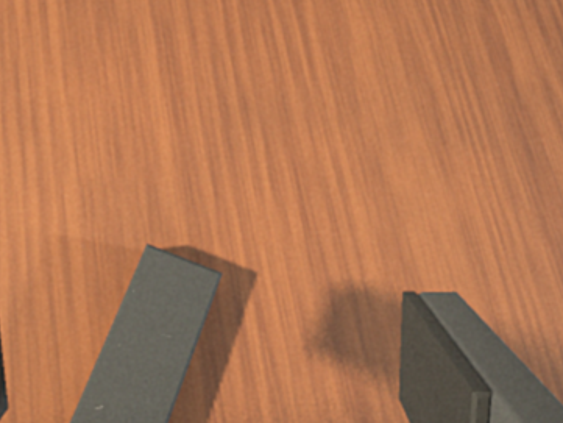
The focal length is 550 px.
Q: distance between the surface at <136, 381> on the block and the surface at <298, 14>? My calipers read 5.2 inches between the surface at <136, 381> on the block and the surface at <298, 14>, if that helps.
5.2 inches.
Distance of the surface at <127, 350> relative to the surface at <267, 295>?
1.7 inches.
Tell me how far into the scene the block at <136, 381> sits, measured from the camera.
5.4 inches.
